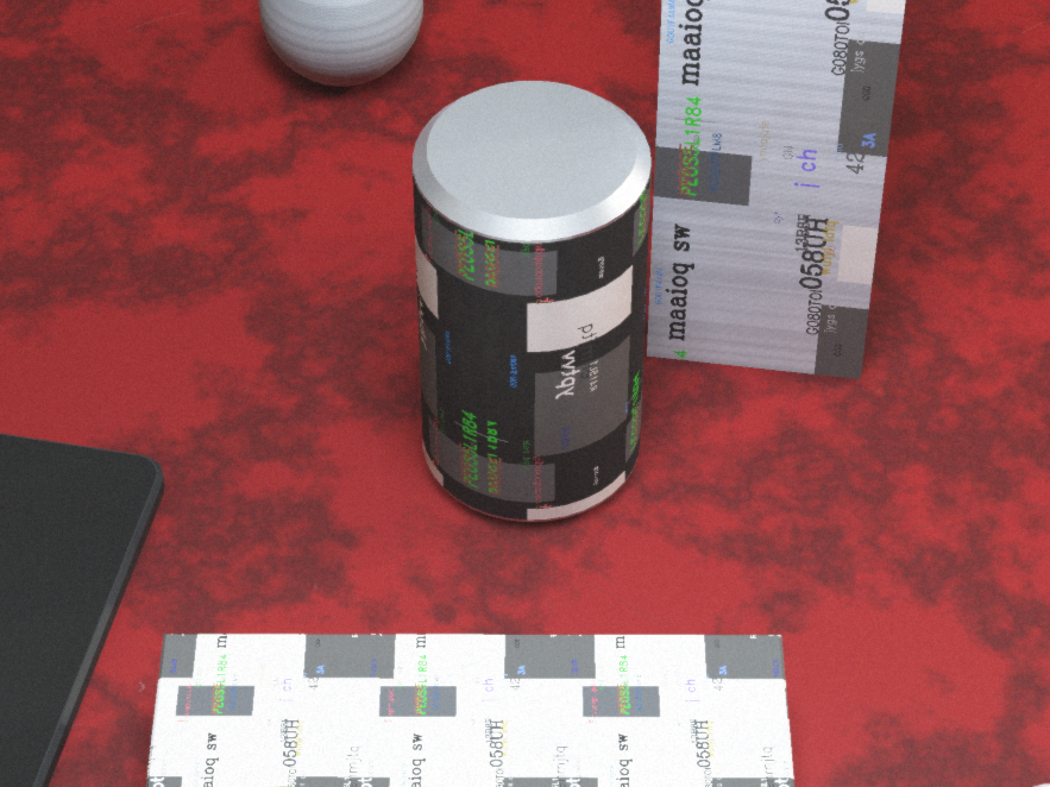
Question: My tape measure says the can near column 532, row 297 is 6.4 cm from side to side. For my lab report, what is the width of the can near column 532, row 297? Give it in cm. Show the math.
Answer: Real size = 6.4 cm (your figure)
No estimate is needed, so the answer is 6.4 cm.
